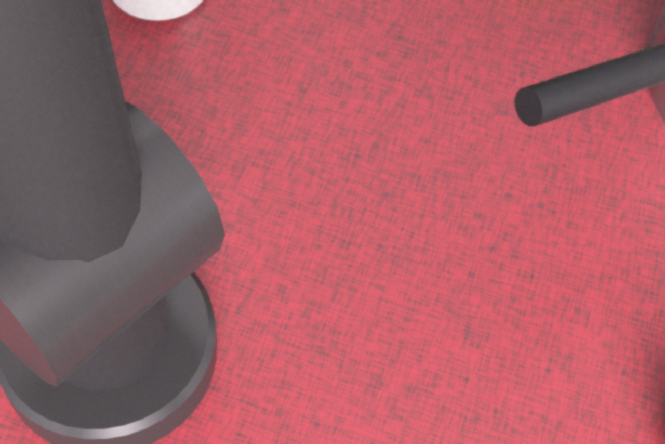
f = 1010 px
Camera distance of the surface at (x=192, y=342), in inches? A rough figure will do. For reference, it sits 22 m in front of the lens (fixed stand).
Roughly 22 inches. The 22 m figure must have the wrong number or unit.

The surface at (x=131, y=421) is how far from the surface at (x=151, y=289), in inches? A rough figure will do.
4 inches.

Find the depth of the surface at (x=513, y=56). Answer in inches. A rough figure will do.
29 inches.

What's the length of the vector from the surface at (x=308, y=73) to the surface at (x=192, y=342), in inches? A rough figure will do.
9 inches.

